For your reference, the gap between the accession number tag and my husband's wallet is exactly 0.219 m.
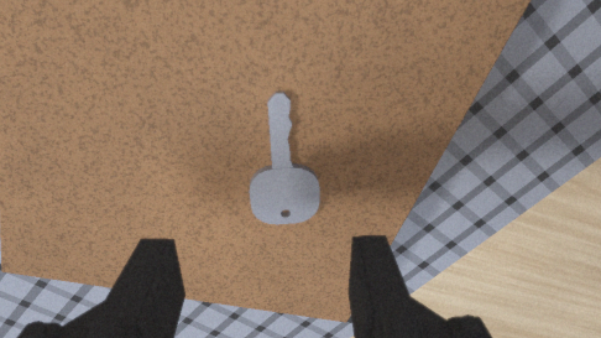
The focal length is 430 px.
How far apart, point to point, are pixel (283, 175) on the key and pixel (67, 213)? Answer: I get 0.085 m.
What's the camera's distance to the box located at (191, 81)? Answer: Depth: 0.142 m.
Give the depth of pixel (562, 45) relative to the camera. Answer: I'd say 0.171 m.
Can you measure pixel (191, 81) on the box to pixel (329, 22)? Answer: About 0.049 m.
